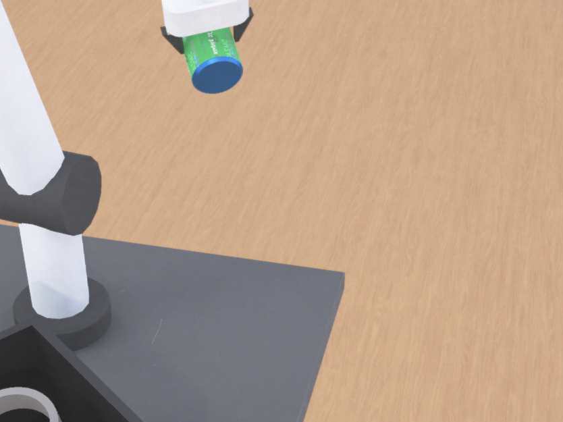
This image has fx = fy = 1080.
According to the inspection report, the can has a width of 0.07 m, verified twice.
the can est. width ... 0.07 m
